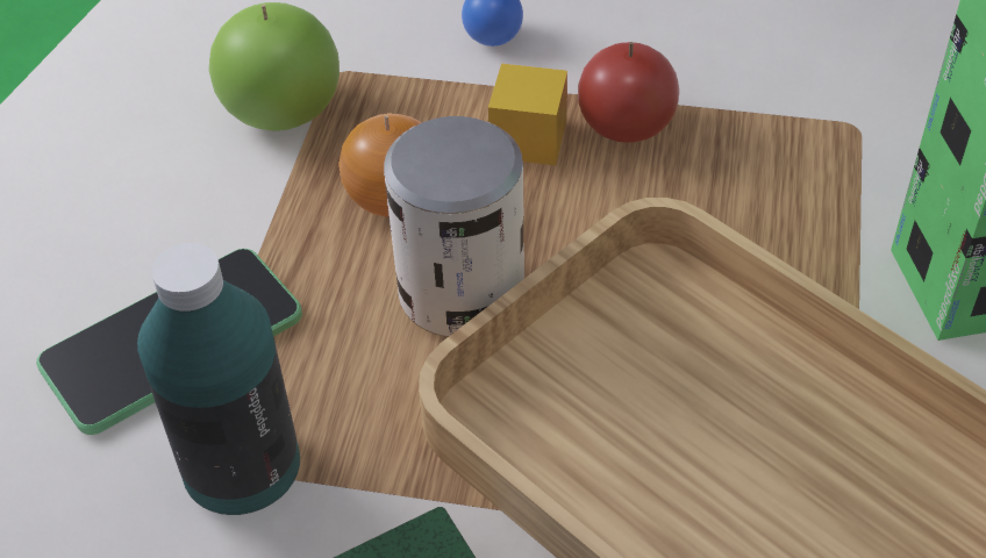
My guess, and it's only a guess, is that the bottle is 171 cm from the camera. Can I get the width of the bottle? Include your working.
Distance from the camera ≈ 66.2 cm
Edge pixels: (154, 398), (278, 357)
Apparent size = sqrt((278 - 154)^2 + (398 - 357)^2) = 131 px
Focal length ≈ 1390 px
Real size = distance from the camera * apparent size / focal length = 66.2 * 131 / 1390 = 6.2 cm
